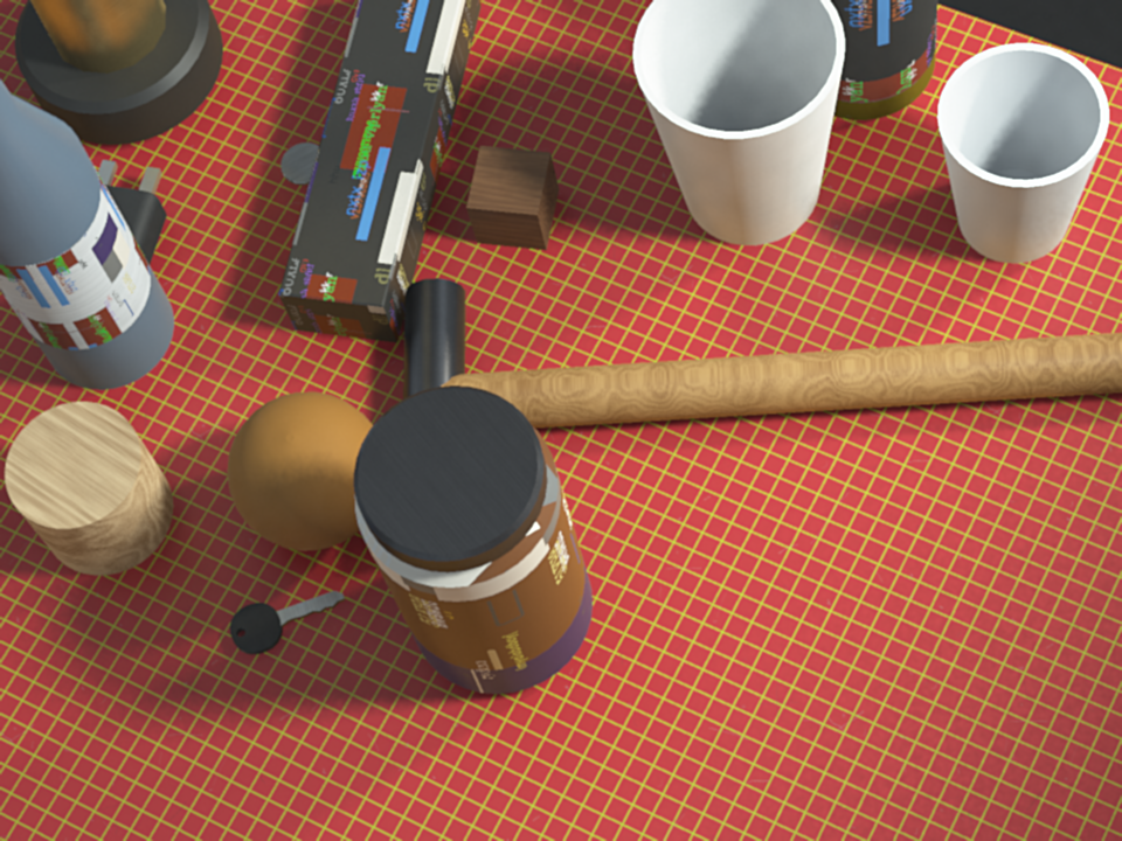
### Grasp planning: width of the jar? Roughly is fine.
I'd put it at 7 centimeters.

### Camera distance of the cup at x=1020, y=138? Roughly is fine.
Looks like 107 centimeters.

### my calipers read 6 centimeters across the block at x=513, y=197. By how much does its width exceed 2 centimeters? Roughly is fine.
It works out to 4 centimeters.

